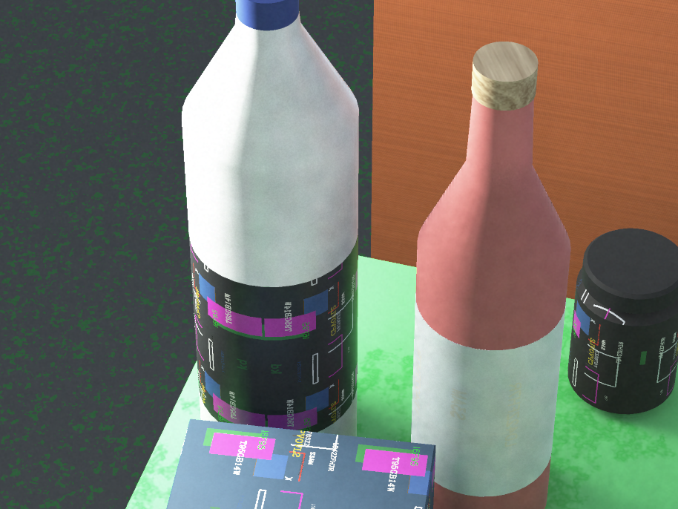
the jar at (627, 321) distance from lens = 121.8 centimeters.
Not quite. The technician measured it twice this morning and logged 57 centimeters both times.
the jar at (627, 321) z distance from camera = 57 centimeters.
